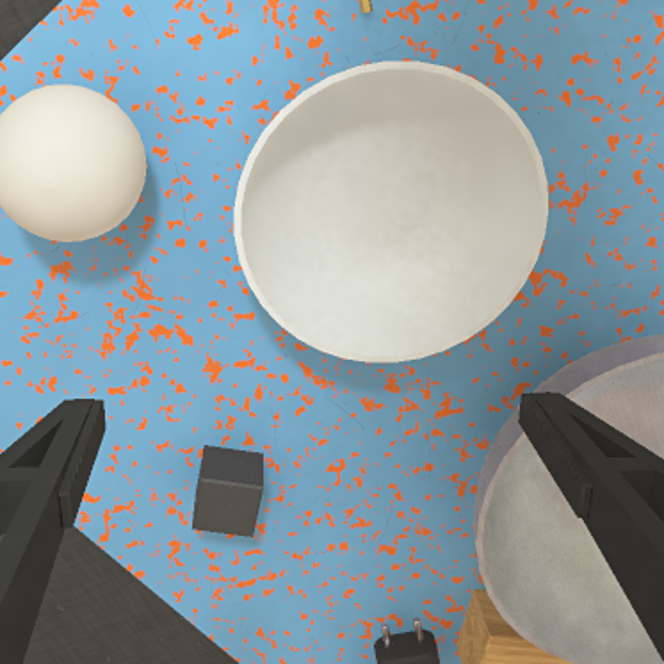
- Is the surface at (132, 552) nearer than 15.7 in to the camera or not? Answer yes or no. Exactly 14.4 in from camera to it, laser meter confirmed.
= yes
